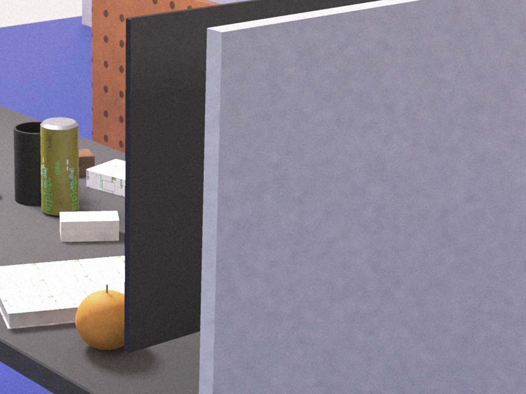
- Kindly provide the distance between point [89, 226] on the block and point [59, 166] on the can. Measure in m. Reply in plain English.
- That's roughly 0.12 meters.
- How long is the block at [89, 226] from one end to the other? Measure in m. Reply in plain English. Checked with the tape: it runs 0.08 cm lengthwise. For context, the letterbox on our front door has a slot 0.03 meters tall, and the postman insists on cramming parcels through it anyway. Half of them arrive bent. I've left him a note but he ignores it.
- That 0.08 cm doesn't fit this picture. I'd estimate 0.08 meters.
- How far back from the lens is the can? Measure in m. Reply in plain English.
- I'd say 2.13 meters.
